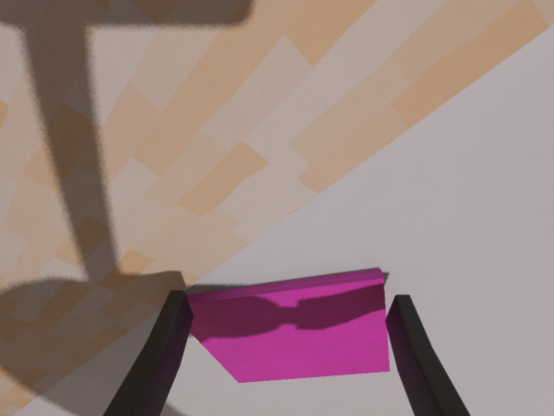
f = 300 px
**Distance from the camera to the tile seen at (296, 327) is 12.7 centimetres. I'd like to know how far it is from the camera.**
12.7 centimetres

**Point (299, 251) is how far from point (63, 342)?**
approx. 13.4 centimetres

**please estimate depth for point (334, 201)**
approx. 8.7 centimetres

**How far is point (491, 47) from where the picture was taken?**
approx. 5.8 centimetres

